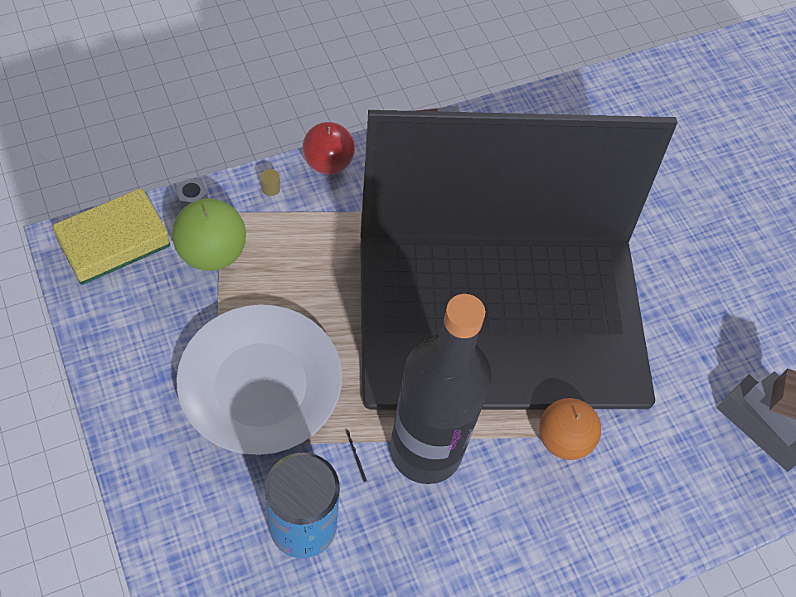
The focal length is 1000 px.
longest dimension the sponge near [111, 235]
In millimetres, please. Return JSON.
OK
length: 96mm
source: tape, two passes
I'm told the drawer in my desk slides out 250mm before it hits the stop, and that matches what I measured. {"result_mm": 96}
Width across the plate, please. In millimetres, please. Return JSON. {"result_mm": 150}
